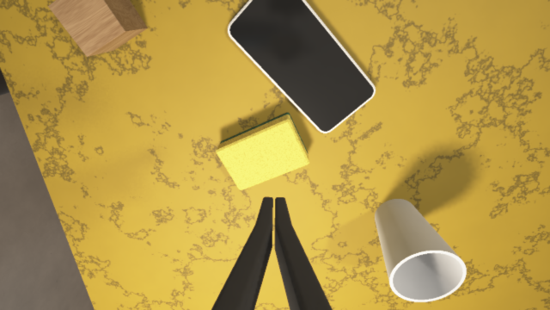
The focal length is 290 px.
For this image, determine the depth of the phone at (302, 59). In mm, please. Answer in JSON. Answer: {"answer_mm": 274}
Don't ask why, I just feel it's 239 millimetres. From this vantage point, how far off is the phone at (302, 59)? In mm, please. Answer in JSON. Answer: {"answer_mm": 274}
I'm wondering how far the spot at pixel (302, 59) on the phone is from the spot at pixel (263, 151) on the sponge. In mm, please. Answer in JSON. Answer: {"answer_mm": 100}
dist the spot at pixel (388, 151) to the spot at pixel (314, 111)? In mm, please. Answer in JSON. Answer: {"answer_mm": 99}
